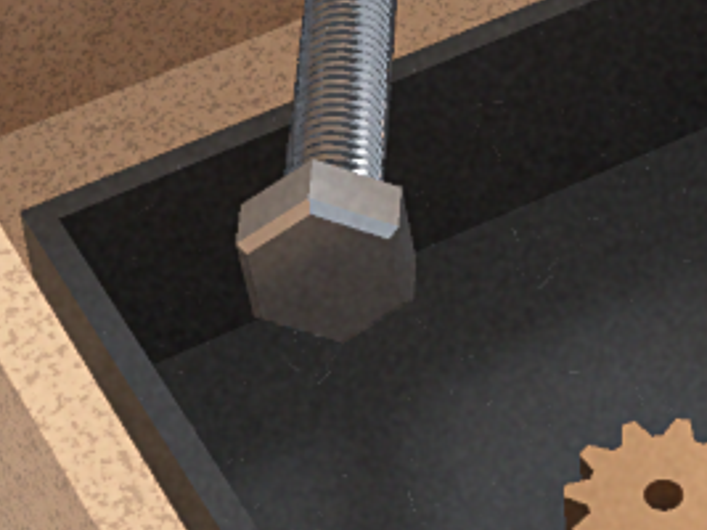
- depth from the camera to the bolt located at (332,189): 64.7cm
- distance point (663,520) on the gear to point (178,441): 10.1cm
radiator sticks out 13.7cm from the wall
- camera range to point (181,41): 80.3cm
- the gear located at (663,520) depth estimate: 68.3cm
